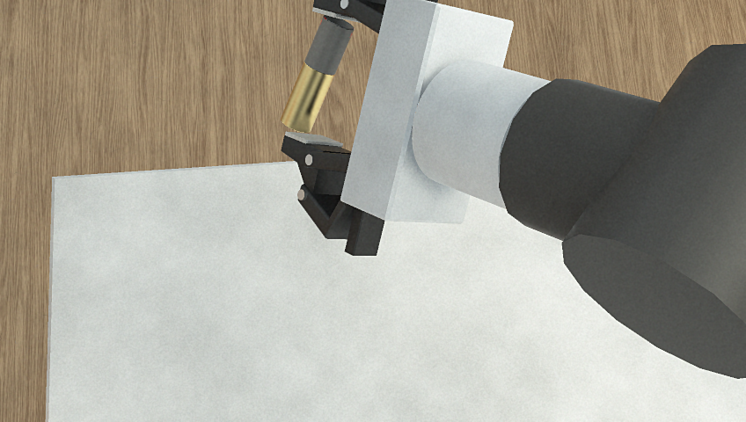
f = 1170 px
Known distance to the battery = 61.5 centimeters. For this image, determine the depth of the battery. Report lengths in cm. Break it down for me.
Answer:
Distance from the camera = 61.5 cm, as given
So the depth is 61.5 cm.
